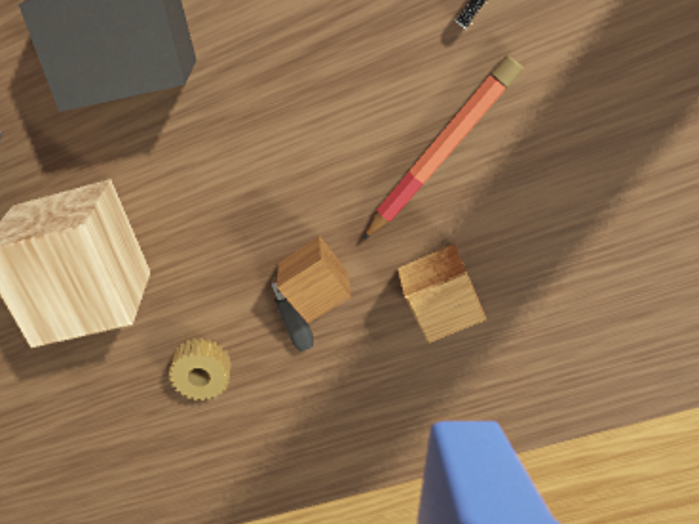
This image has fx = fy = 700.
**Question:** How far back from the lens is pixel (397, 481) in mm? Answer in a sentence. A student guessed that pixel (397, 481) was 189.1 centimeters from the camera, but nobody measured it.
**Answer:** Along the camera's viewing axis, pixel (397, 481) is 493 millimetres out.

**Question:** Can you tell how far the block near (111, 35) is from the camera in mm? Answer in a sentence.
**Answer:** In camera coordinates, the block near (111, 35) has a depth of 298 millimetres.

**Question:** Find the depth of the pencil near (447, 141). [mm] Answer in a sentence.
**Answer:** The range from the camera to the pencil near (447, 141) is 367 millimetres.

